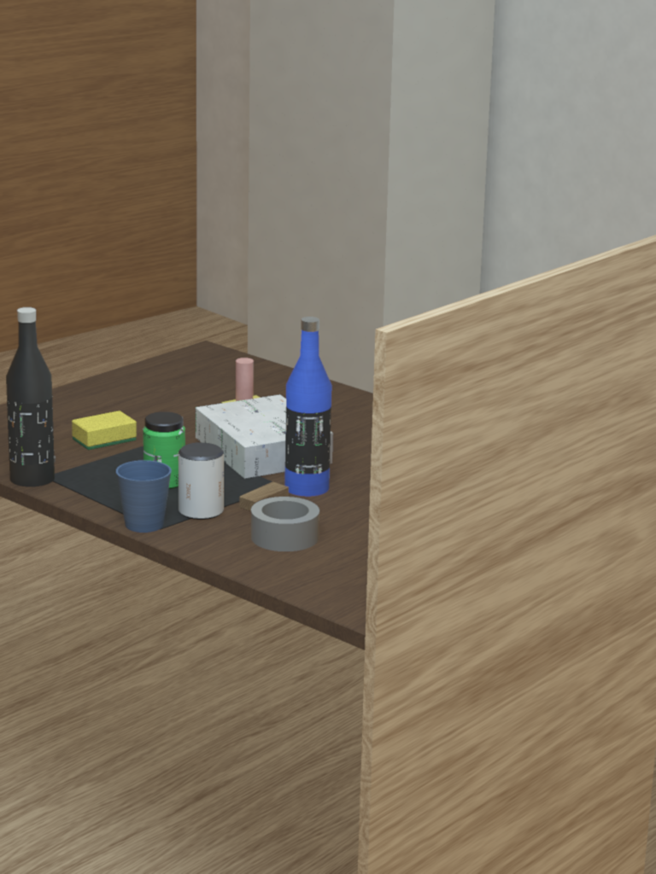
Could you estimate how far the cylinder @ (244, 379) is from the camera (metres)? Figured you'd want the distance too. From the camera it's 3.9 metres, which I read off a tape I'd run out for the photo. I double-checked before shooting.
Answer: 3.9 metres
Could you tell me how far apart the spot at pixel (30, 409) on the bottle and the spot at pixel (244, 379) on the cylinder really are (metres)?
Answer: about 0.52 metres
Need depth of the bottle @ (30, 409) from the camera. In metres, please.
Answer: about 3.54 metres
